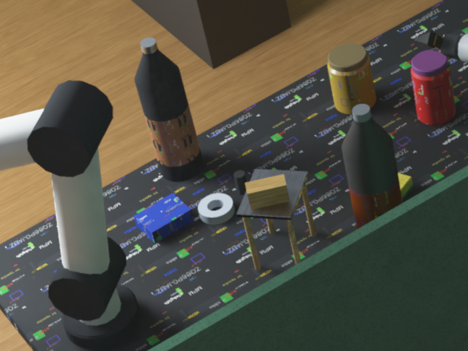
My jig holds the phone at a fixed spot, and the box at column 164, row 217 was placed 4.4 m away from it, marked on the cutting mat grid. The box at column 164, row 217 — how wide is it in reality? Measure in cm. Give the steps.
Depth = 440.0 cm (from the question)
Opposite edges: (142, 230), (185, 205)
Size in pixels = √((185 - 142)² + (230 - 205)²) = 50 px
Focal length ≈ 1680 px
True size = depth · size in pixels / focal length = 440.0 · 50 / 1680 = 13.1 cm
